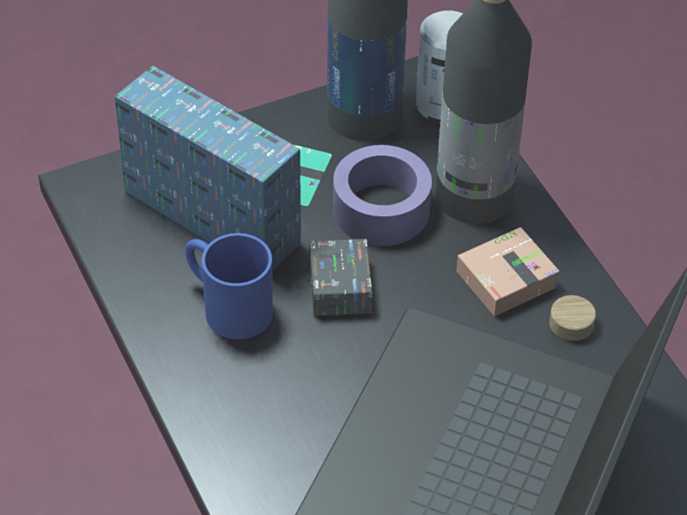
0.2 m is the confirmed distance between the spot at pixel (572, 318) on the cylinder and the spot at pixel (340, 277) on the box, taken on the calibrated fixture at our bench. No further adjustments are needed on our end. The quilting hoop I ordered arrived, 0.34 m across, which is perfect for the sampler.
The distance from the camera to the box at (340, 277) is 1.6 m.
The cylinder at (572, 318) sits 1.59 m from the camera.
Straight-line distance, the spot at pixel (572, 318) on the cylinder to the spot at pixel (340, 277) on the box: 0.2 m.
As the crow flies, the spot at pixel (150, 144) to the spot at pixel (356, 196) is 0.18 m.
